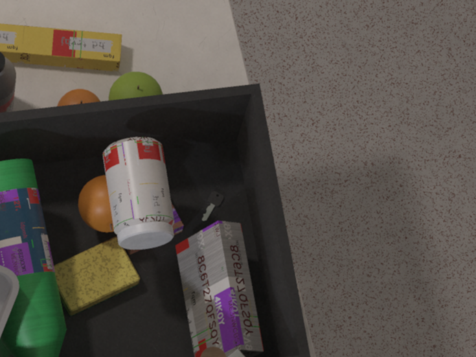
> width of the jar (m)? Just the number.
0.08
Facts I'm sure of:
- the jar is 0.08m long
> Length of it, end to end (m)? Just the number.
0.08
